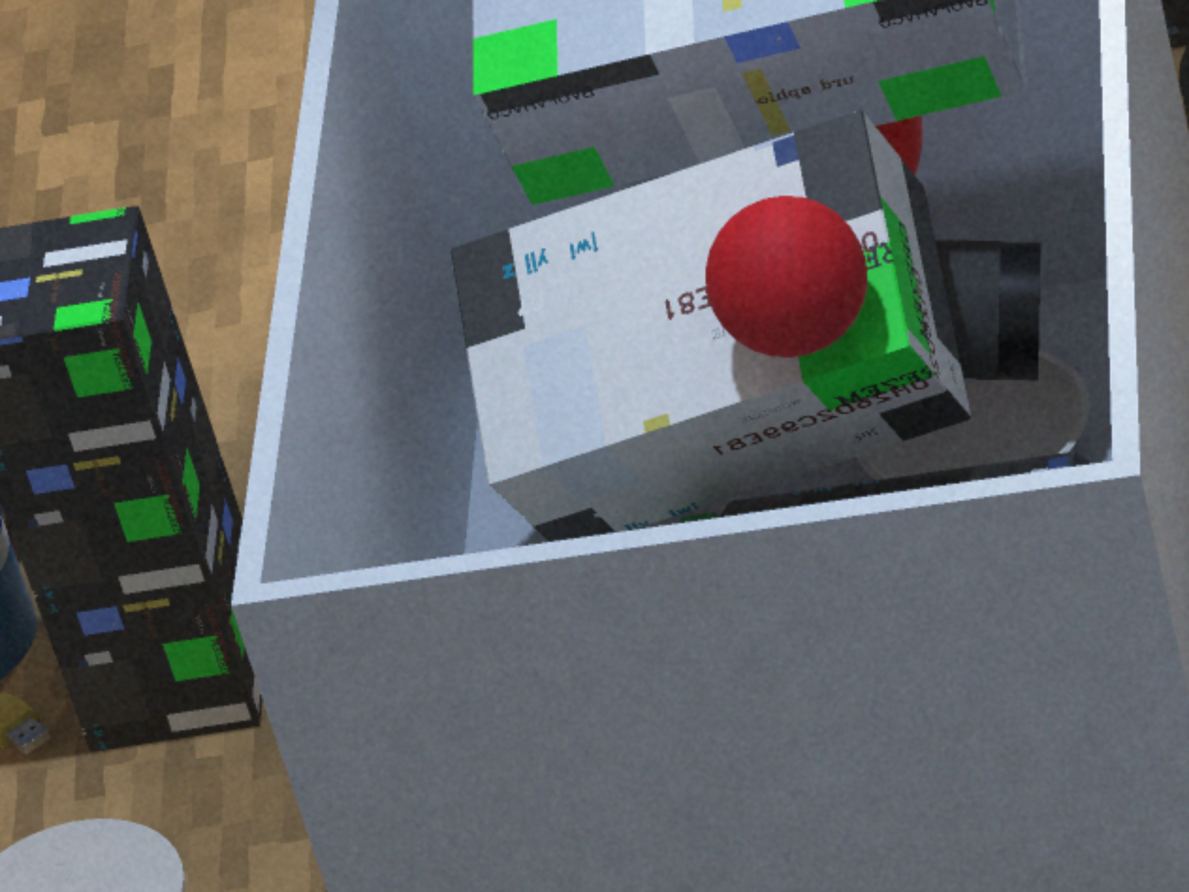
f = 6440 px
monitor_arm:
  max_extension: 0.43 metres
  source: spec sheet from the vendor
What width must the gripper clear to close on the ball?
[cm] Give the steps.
Distance from the camera ≈ 223.4 cm
Endpoints: (706, 276), (866, 276)
Size in the image = 866 - 706 = 160 px
Real size = distance from the camera * size in the image / focal length = 223.4 * 160 / 6440 = 5.6 cm
